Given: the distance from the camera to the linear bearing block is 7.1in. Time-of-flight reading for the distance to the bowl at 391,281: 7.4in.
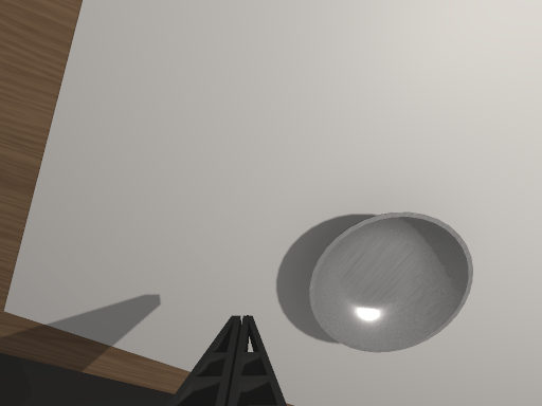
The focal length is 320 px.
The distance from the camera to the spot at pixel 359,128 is 6.3in.
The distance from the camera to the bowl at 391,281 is 7.4in.
